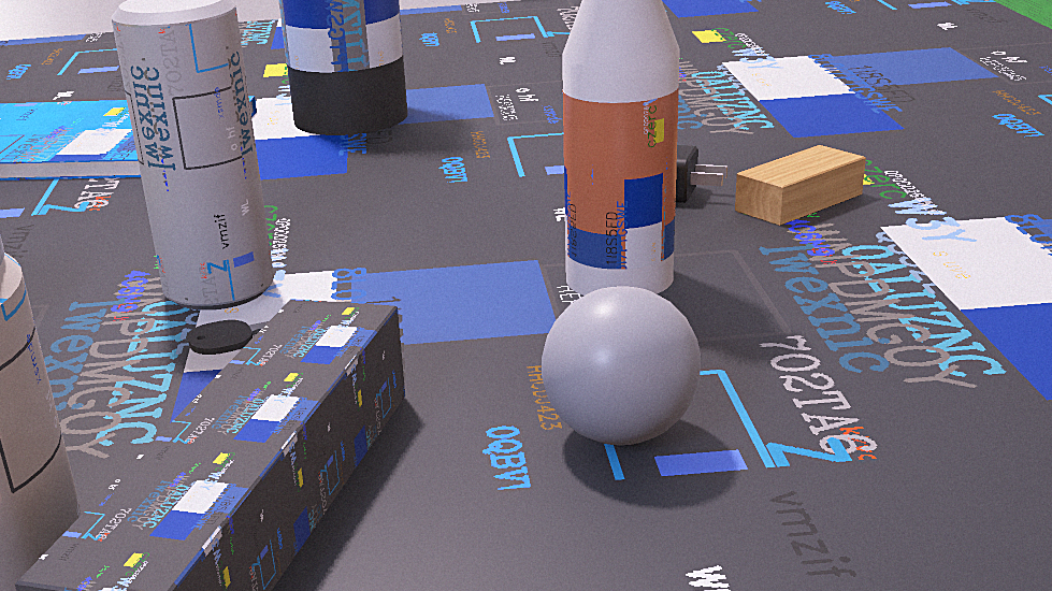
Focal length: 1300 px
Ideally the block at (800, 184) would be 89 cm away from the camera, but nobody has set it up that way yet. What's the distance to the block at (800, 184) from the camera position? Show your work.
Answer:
Actual size ≈ 7.1 cm
Edge pixels: (735, 207), (864, 162)
Size in the image = √((864 − 735)² + (207 − 162)²) = 137 px
Distance from the camera = focal length × actual size ÷ size in the image = 1300 × 7.1 ÷ 137 = 67.4 cm
